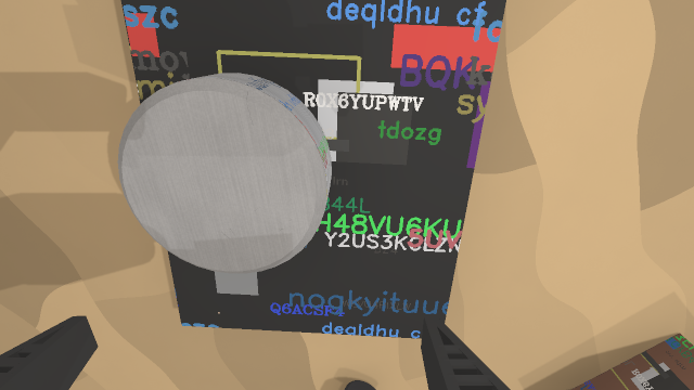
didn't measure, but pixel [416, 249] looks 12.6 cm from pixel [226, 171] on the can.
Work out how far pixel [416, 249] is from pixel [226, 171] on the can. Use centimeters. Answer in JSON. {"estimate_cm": 10.6}
